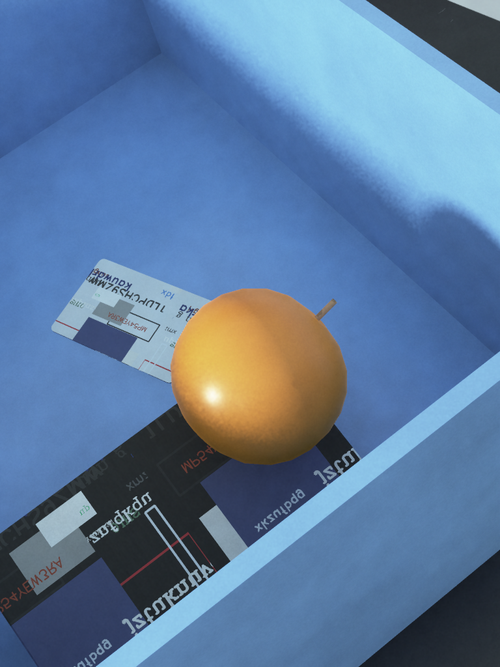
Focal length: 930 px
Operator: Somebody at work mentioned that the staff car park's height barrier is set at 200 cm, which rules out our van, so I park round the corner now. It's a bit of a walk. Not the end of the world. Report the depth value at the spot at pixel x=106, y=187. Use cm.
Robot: 57.8
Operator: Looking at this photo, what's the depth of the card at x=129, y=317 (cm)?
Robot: 52.1
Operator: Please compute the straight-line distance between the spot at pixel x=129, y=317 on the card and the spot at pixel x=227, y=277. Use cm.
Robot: 6
